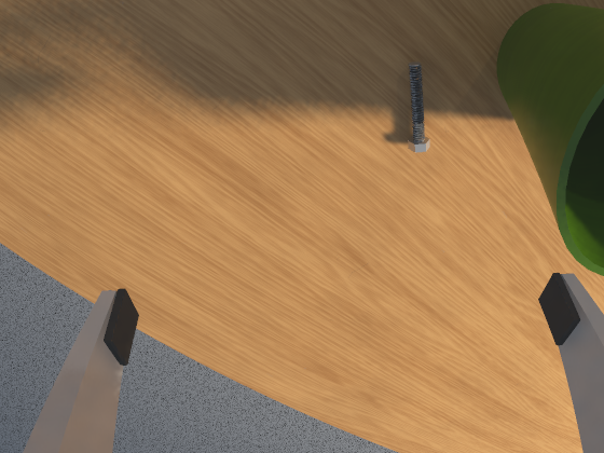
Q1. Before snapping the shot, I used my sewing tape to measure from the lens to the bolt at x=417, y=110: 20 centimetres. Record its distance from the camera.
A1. 20 centimetres

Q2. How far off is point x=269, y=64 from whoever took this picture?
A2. 19.9 centimetres

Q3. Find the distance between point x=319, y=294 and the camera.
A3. 28.9 centimetres

